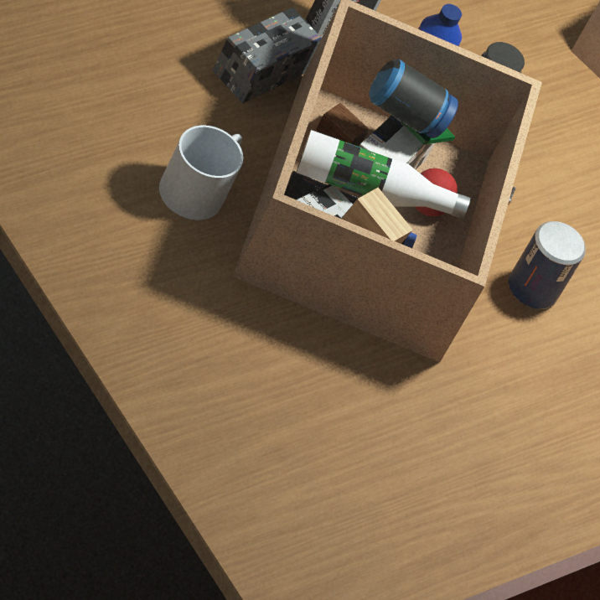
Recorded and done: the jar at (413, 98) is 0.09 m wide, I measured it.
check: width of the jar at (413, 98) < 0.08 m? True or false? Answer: False
